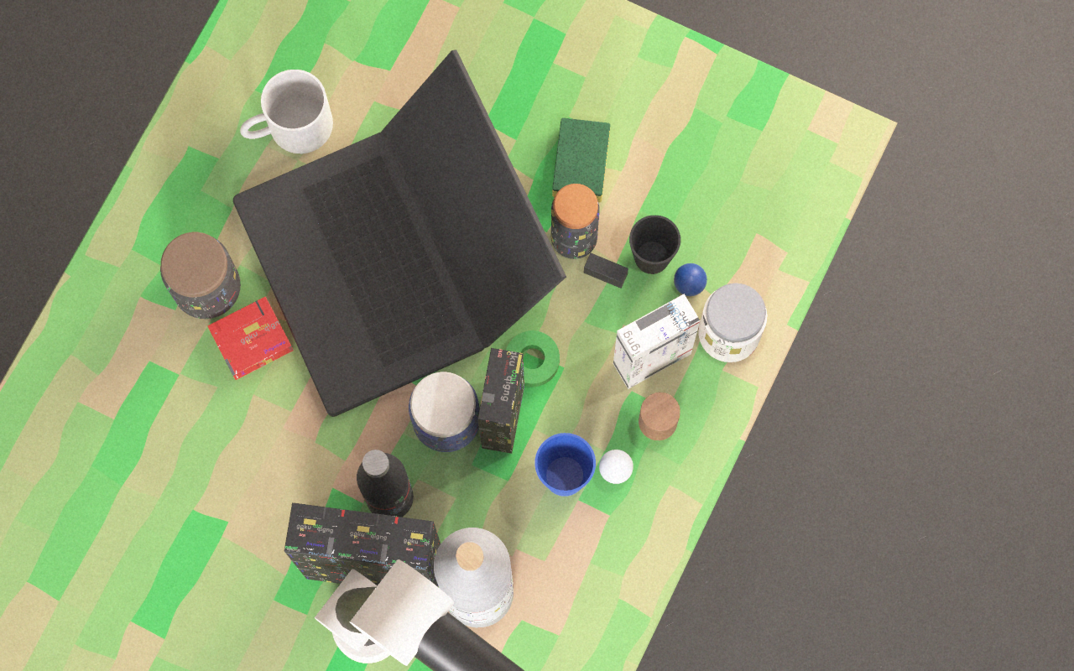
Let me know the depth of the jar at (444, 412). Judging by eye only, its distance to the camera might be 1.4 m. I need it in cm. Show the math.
Real size ≈ 8.6 cm
Edge pixels: (409, 411), (478, 411)
Size in pixels = 478 - 409 = 69 px
Focal length ≈ 2110 px
Depth = focal length × real size / size in pixels = 2110 × 8.6 / 69 = 263.0 cm
